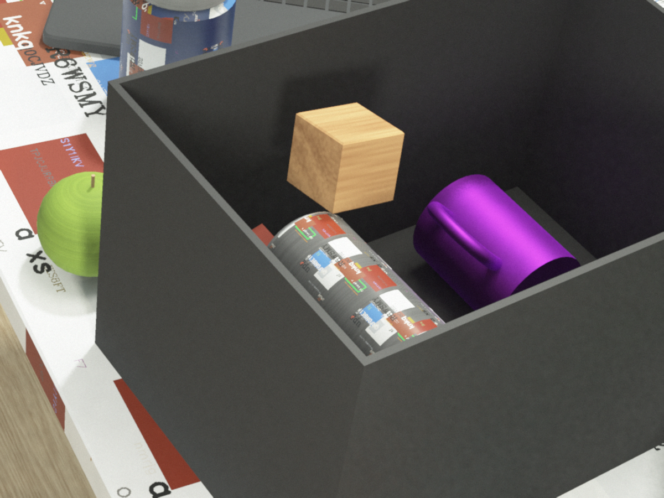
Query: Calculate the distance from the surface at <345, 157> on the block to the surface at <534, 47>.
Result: 27 cm
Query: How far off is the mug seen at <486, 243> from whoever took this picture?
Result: 112 cm
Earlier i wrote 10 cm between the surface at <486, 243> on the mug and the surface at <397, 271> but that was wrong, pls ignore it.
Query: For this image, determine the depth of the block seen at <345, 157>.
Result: 96 cm
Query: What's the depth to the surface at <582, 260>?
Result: 122 cm
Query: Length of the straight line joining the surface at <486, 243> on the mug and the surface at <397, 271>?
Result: 9 cm
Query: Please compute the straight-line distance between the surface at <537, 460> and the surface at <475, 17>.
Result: 31 cm
